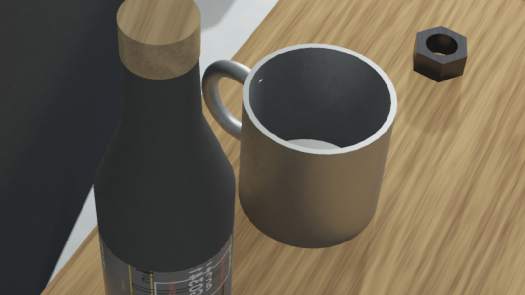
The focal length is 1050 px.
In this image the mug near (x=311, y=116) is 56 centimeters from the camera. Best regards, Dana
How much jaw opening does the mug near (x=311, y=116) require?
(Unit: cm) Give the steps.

Distance from the camera = 56.0 cm, as given
Endpoints: (239, 160), (392, 130)
Span in pixels = √((392 - 239)² + (160 - 130)²) = 156 px
True span = distance from the camera · span in pixels / focal length = 56.0 · 156 / 1050 = 8.3 cm
